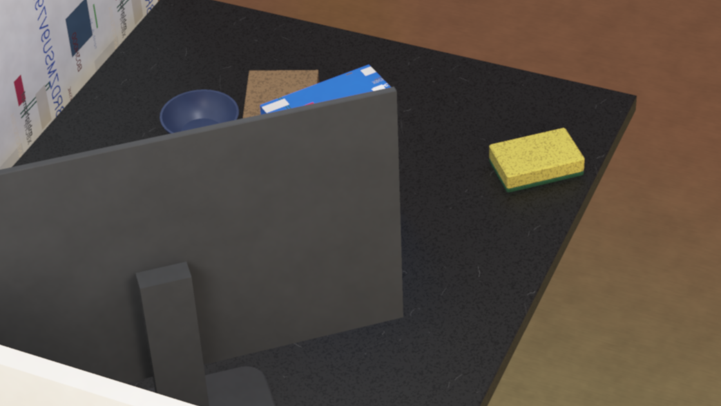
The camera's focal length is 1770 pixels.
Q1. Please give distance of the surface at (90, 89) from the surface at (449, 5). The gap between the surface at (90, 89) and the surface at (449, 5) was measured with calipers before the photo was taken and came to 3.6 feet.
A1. 3.6 feet.

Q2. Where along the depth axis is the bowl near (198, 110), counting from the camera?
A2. 6.5 feet.

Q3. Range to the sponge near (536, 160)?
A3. 6.1 feet.

